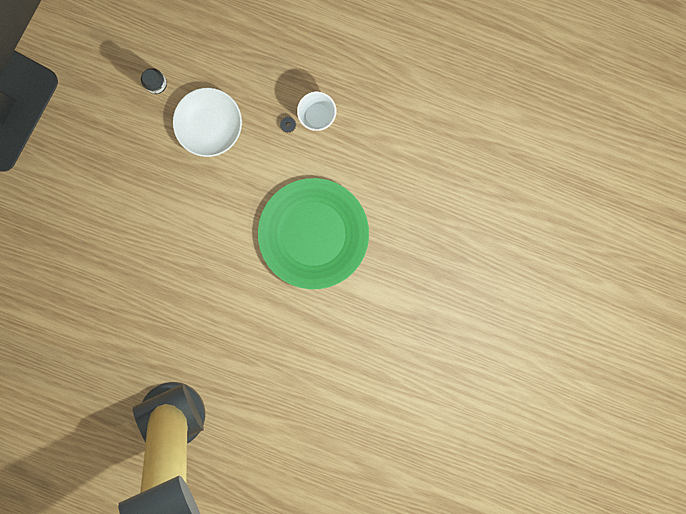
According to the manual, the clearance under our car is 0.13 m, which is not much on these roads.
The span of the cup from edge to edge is 0.07 m.
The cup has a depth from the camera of 3.4 m.
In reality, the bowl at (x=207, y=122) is 0.13 m wide.
